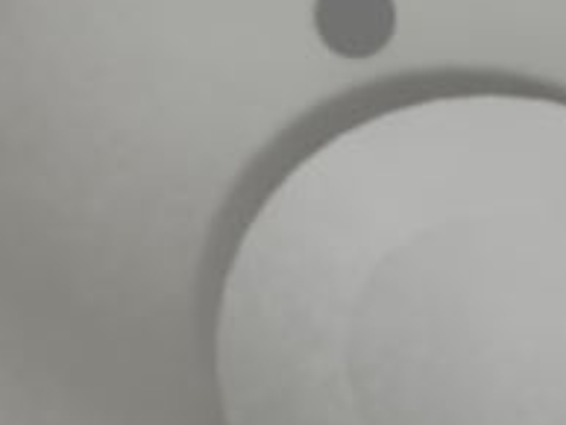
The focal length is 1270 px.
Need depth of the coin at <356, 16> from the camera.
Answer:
0.367 meters.
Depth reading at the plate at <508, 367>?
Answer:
0.379 meters.
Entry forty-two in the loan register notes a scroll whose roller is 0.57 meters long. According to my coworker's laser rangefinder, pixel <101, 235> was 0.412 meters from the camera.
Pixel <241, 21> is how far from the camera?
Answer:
0.38 meters.
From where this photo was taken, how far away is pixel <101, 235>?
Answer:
0.412 meters.
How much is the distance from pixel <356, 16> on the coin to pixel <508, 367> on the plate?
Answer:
0.114 meters.
